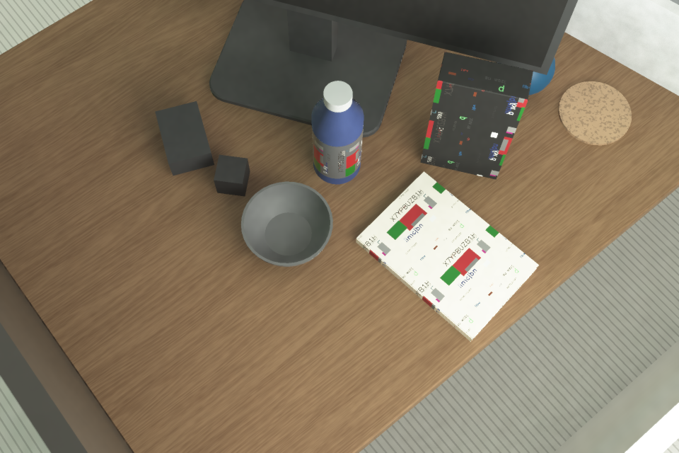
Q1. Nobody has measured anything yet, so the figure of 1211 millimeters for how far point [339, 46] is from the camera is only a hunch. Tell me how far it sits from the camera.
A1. ~1063 millimeters

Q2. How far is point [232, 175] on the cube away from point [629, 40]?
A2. ~510 millimeters

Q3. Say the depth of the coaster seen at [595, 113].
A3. ~1034 millimeters

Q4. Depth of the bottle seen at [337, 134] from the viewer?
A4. ~894 millimeters

